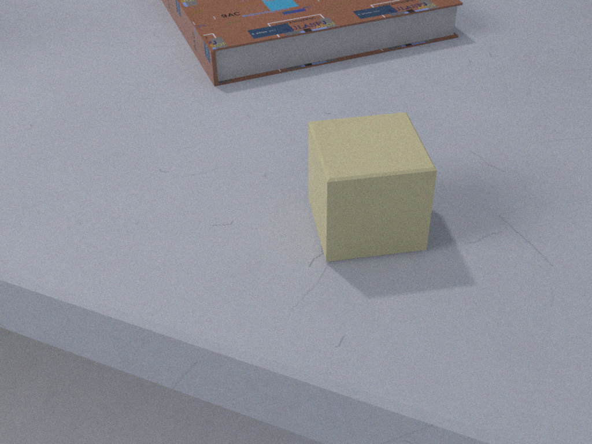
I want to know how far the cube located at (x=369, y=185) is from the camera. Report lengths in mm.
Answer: 216mm, roughly.
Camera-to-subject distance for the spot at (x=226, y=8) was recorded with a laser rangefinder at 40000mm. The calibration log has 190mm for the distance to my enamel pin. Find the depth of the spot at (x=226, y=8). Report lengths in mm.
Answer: That 40000mm doesn't fit this picture. I'd estimate 343mm.
